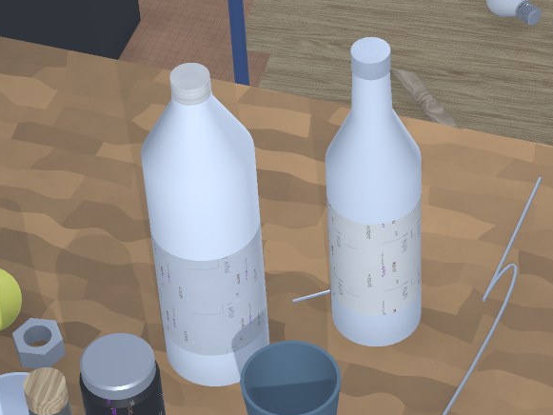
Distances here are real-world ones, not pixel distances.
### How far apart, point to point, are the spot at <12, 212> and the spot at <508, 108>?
1.29 m

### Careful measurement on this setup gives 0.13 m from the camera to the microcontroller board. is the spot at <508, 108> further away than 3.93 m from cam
No

